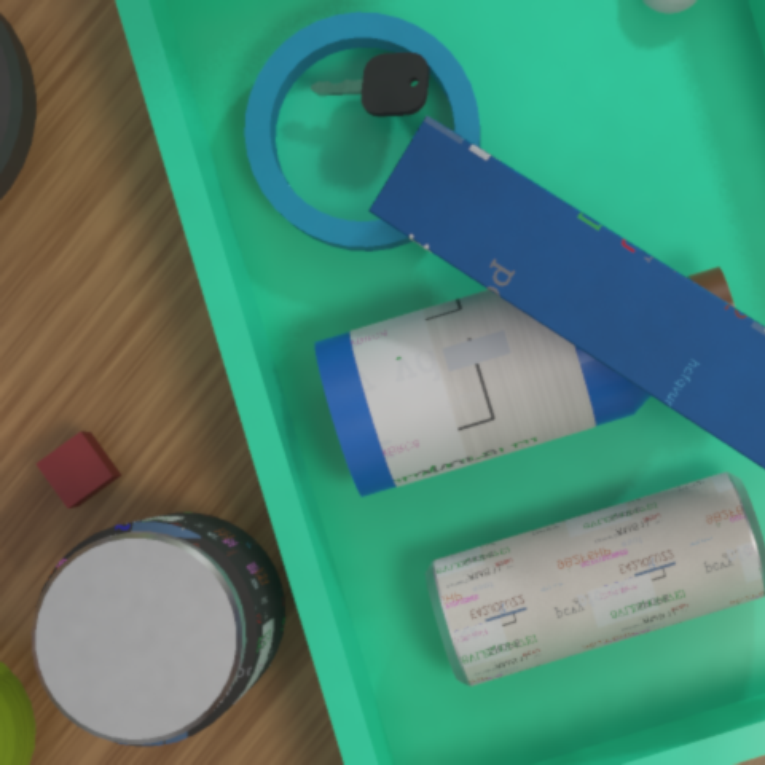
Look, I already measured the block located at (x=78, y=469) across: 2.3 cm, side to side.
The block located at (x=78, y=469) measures 2.3 cm across.
